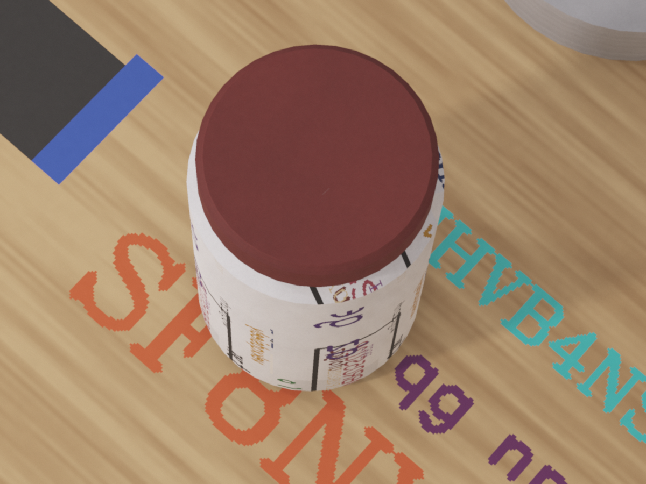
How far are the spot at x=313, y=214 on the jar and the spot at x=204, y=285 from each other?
Roughly 0.076 m
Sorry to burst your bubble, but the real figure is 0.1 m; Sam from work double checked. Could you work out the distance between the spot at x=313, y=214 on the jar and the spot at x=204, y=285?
0.1 m
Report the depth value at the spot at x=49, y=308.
Roughly 0.922 m
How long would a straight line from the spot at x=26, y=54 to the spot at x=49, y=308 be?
Roughly 0.11 m
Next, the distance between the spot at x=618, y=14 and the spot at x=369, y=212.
Roughly 0.213 m
